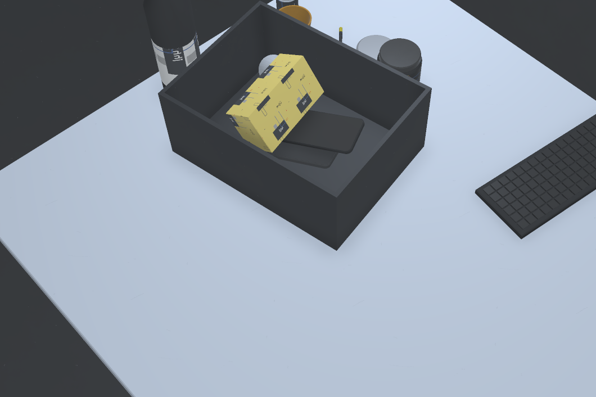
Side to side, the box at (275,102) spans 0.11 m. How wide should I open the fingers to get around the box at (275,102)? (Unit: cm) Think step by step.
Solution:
Real size ≈ 11.0 cm (as stated)
So the width is 11.0 cm.
